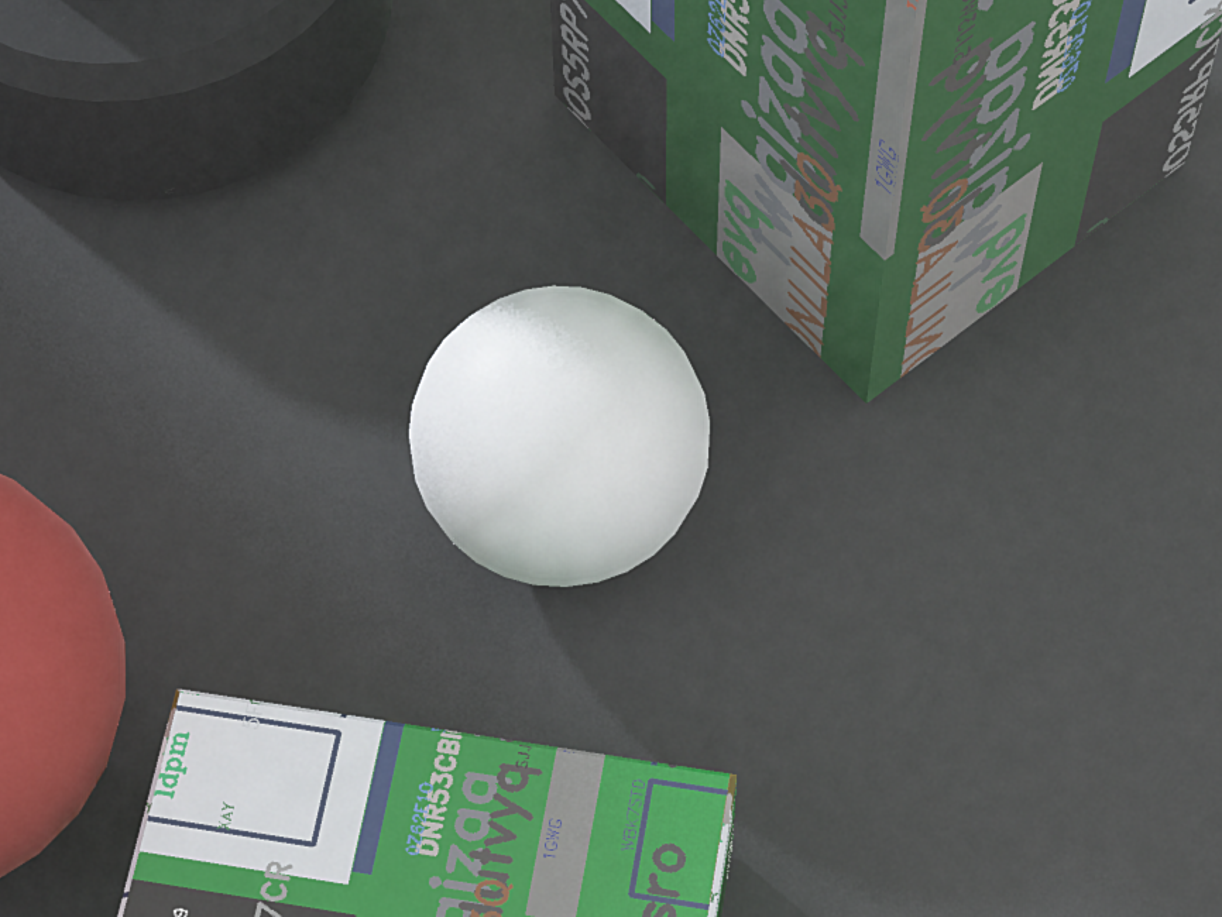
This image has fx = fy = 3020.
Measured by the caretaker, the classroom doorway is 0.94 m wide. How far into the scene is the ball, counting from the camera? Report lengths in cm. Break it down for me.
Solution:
Real span ≈ 4.2 cm
Endpoints: (409, 436), (709, 436)
Span in the image = 709 − 409 = 300 px
Depth = focal length × real span / span in the image = 3020 × 4.2 / 300 = 42.3 cm
